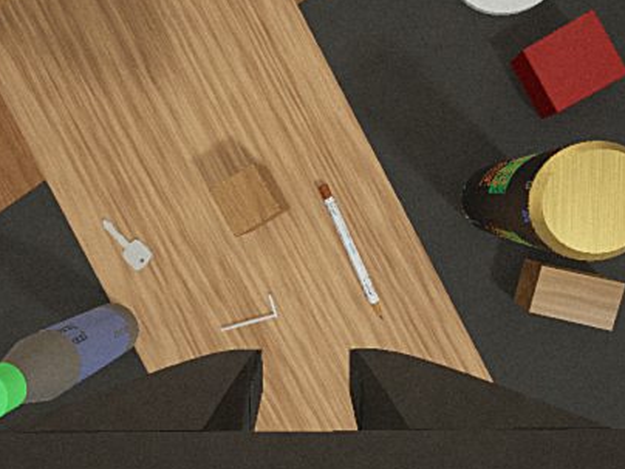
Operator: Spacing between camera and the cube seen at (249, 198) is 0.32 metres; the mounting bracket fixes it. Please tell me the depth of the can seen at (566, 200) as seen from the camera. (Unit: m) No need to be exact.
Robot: 0.19
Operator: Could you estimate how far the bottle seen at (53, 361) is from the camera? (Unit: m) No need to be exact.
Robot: 0.29
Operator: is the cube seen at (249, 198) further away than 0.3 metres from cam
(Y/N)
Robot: Y
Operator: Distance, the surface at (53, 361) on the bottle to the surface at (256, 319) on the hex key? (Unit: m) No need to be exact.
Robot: 0.16
